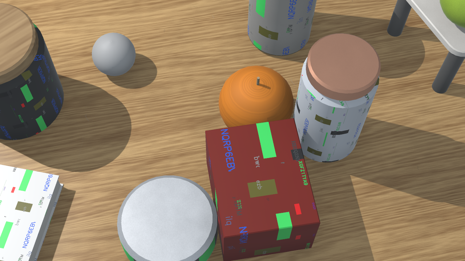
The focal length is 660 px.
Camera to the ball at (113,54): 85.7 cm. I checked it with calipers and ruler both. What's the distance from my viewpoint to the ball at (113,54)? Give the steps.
Depth ≈ 85.7 cm (from the question)
Answer: 85.7 cm
